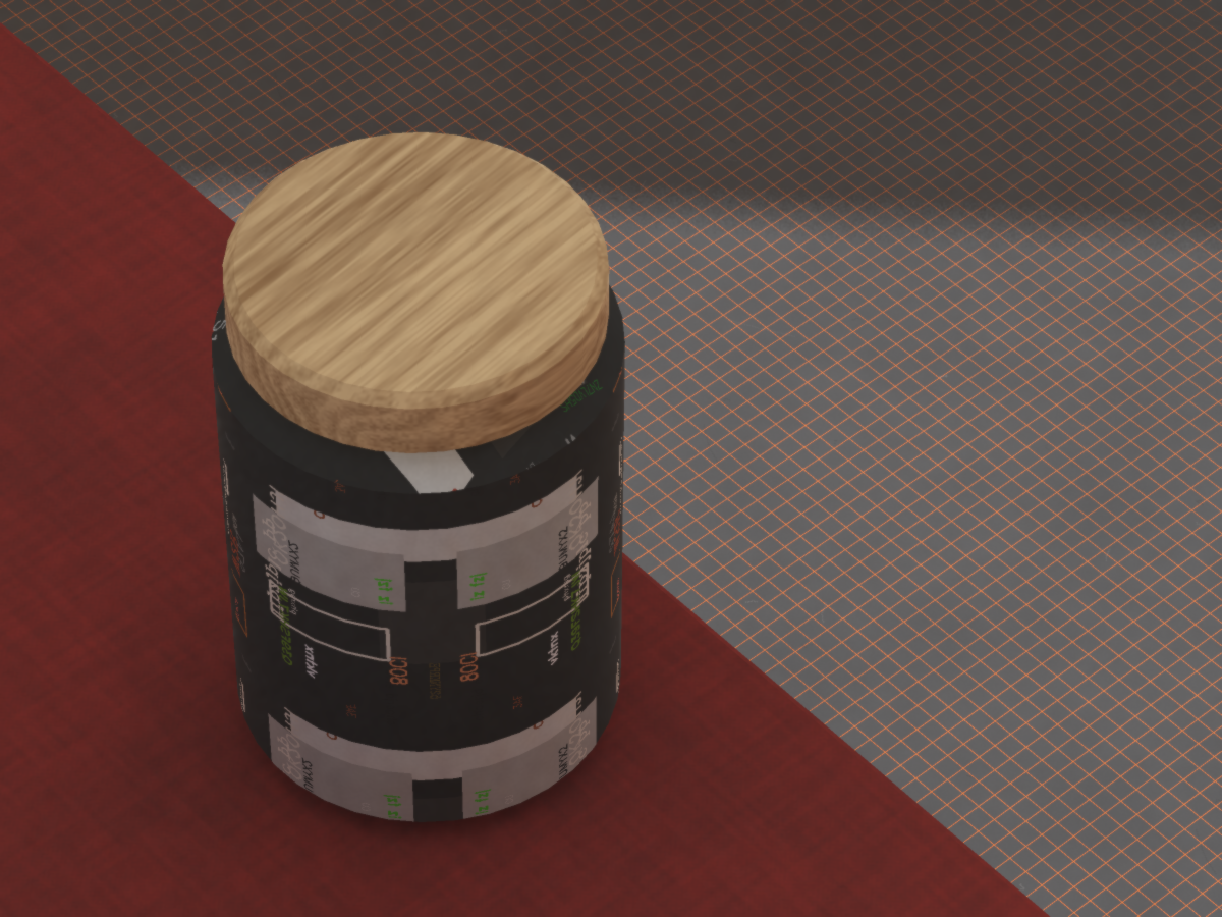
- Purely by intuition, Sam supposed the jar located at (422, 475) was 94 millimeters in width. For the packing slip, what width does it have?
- 71 millimeters.
